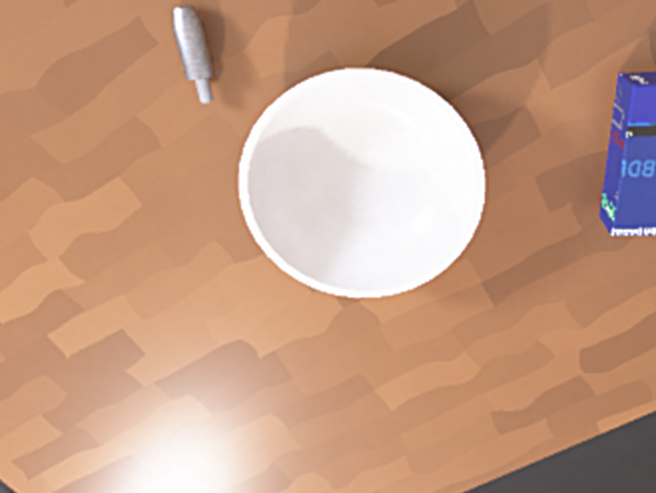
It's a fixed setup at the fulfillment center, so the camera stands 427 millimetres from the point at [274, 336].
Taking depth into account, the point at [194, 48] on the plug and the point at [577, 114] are 197 millimetres apart.
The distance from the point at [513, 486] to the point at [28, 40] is 1870 millimetres.
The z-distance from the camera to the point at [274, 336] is 427 millimetres.
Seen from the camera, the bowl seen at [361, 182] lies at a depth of 369 millimetres.
